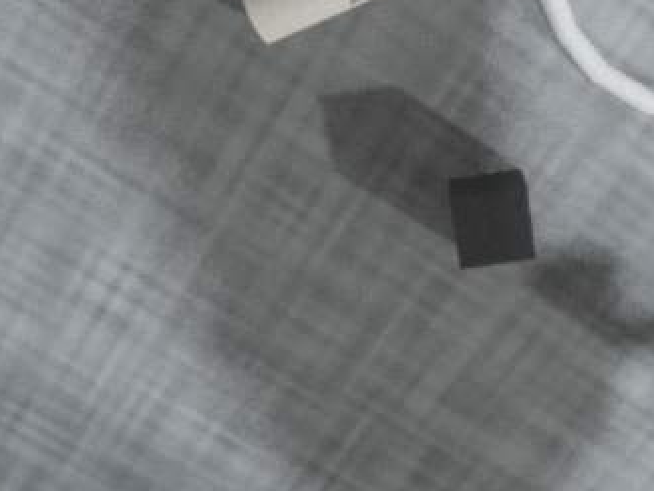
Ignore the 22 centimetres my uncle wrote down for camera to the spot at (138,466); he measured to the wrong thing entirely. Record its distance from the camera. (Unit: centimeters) 29.7
